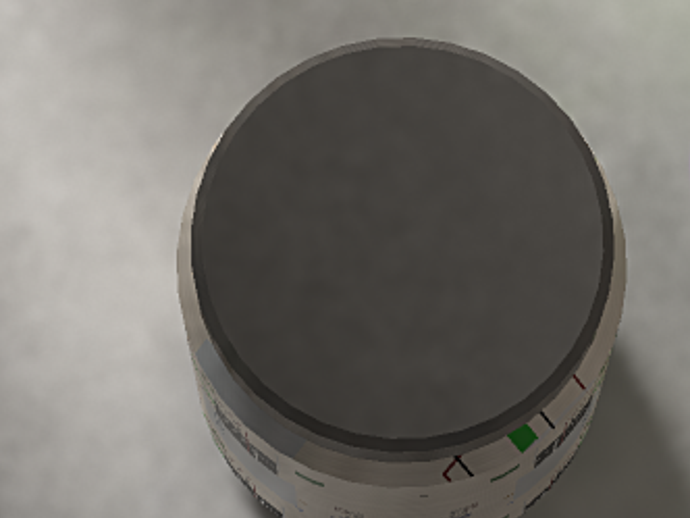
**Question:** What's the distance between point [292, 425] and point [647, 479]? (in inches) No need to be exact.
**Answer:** 5

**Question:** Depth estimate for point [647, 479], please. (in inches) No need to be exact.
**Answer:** 34

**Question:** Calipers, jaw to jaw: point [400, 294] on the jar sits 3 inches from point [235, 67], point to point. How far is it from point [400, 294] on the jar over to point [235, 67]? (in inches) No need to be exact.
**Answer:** 3

